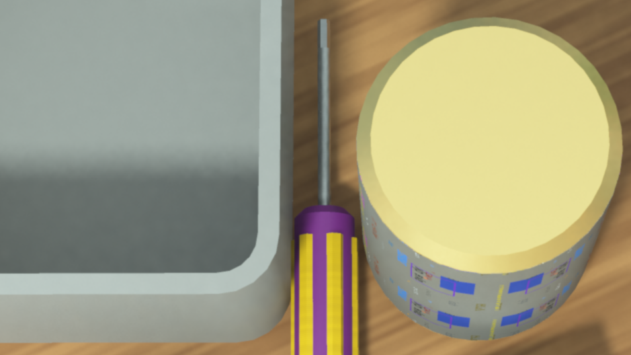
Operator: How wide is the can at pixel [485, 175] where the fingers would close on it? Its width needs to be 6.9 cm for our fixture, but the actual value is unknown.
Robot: Close to 7.2 cm.
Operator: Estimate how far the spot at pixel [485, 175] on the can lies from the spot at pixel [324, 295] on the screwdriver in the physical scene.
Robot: 10.3 cm
